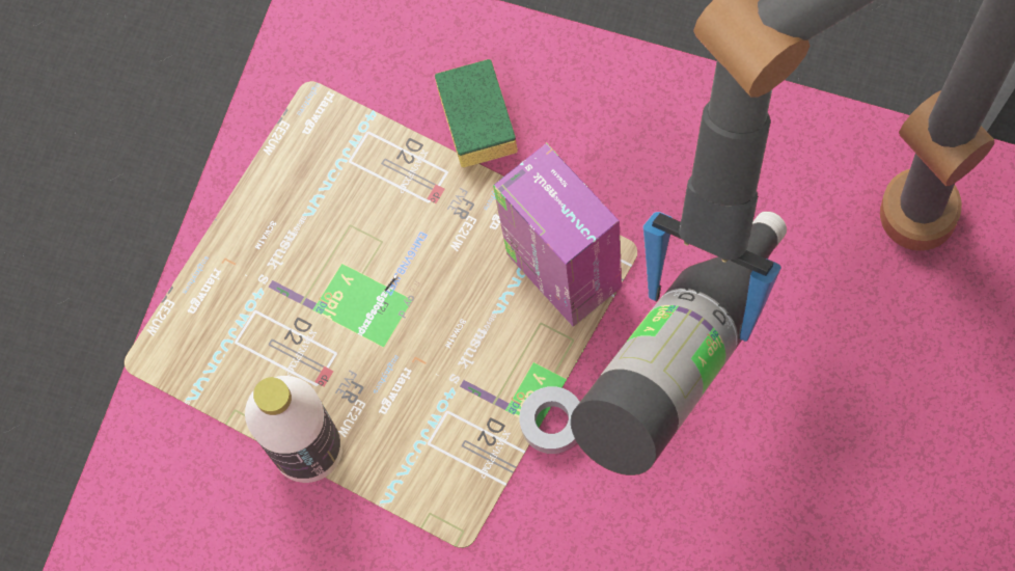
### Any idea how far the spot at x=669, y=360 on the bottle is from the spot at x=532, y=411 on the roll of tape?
0.3 m.

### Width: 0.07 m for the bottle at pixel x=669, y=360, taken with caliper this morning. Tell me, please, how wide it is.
0.07 m.

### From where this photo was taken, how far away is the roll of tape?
1.69 m.

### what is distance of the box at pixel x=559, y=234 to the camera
1.58 m.

